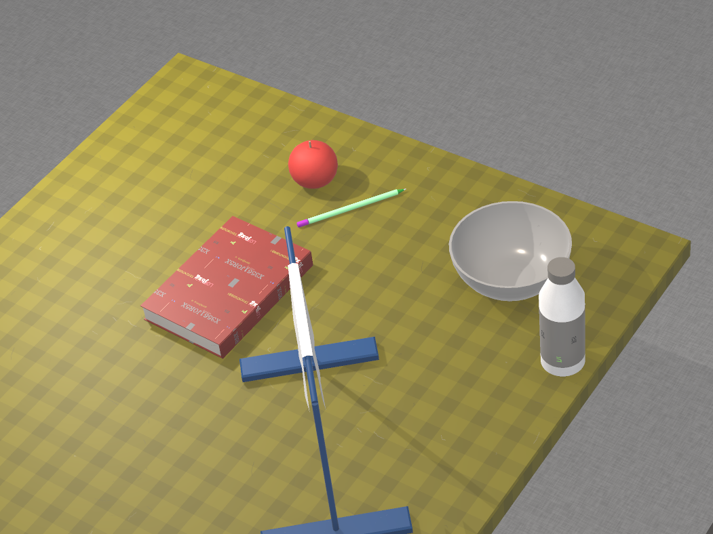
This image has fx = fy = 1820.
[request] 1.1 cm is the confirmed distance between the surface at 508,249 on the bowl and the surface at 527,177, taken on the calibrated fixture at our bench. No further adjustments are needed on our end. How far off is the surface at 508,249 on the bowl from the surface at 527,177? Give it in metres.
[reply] I think there's been a mix-up: it looks like 1.12 m, not 1.1 cm.
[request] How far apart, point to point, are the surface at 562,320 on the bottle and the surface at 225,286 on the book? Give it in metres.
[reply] About 0.43 m
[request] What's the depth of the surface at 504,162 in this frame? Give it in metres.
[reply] About 3.35 m
